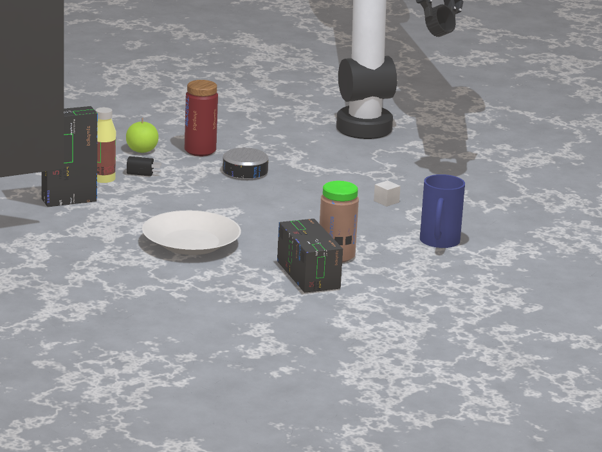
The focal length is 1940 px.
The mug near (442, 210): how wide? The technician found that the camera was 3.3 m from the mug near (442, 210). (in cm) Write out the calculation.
Depth = 330.0 cm (given)
Edge pixels: (422, 209), (462, 212)
Apparent span = sqrt((462 - 422)^2 + (212 - 209)^2) = 40 px
Actual span = depth * apparent span / focal length = 330.0 * 40 / 1940 = 6.8 cm
